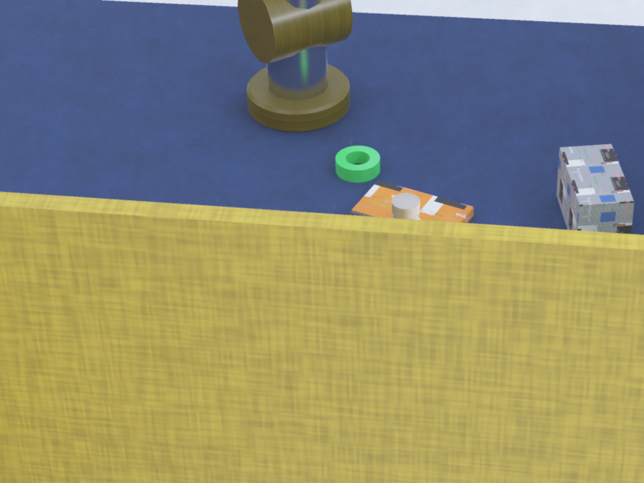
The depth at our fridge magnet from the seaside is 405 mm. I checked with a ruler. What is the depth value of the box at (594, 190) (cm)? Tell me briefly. It's 198 cm away.
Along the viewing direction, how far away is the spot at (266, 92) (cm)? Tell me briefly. 226 cm or so.
